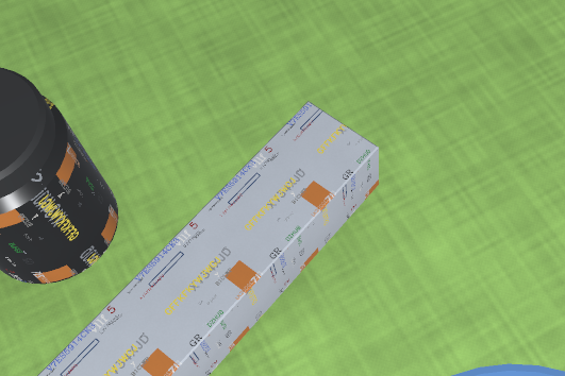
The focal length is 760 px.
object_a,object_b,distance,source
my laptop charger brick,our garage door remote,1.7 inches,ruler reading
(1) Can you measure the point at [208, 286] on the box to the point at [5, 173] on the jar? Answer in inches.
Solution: 3.9 inches
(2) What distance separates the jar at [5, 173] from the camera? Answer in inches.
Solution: 13.1 inches
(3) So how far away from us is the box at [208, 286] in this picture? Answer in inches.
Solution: 14.2 inches
